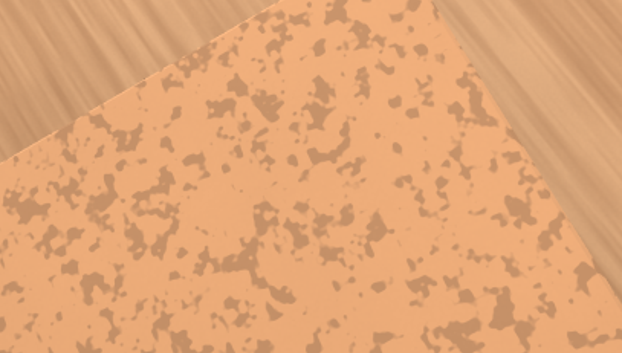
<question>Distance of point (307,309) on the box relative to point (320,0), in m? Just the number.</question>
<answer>0.058</answer>
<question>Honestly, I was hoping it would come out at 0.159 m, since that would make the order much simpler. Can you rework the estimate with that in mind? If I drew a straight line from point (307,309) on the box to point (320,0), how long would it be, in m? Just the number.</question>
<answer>0.058</answer>
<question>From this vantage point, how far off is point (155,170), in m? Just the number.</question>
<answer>0.16</answer>
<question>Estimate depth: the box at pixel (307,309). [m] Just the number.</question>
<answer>0.147</answer>
